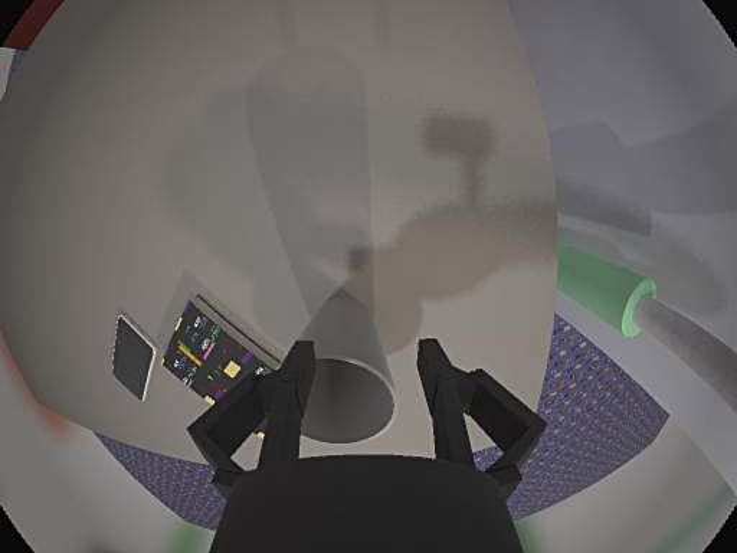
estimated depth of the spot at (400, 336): 26.1 centimeters
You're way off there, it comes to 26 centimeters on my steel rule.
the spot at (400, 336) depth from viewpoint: 26 centimeters
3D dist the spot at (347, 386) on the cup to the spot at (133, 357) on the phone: 32.6 centimeters
